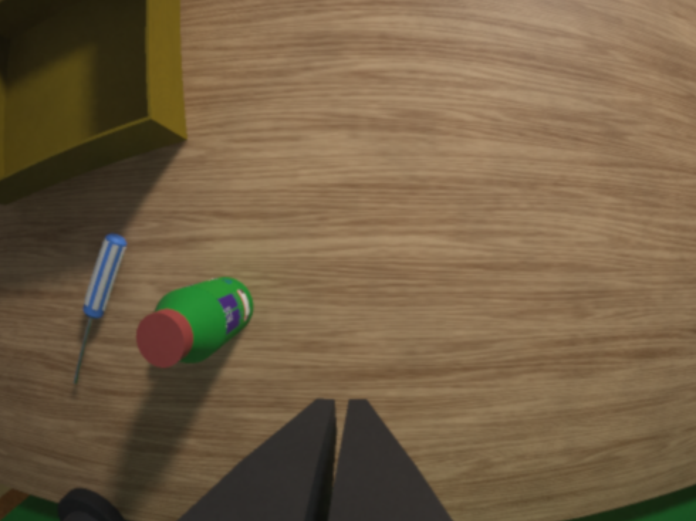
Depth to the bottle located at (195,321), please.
Approx. 222 mm.

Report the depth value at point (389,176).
Approx. 319 mm.

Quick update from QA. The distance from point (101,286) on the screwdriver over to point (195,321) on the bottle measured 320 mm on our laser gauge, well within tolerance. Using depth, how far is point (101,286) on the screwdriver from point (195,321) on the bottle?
320 mm.

